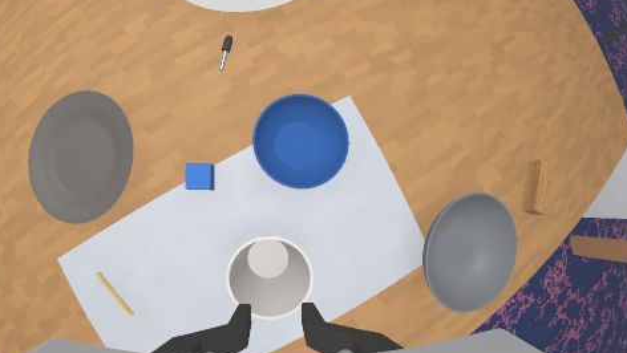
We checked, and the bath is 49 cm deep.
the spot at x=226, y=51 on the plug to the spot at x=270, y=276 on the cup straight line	30.5 cm
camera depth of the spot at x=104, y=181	36 cm
